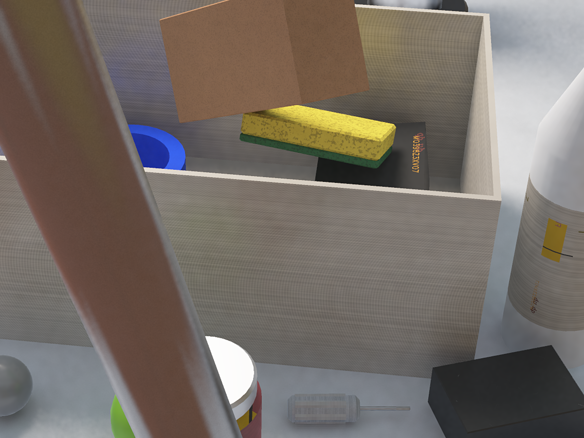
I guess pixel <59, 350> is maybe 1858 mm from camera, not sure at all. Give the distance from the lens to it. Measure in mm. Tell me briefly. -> The range from the camera to pixel <59, 350> is 873 mm.
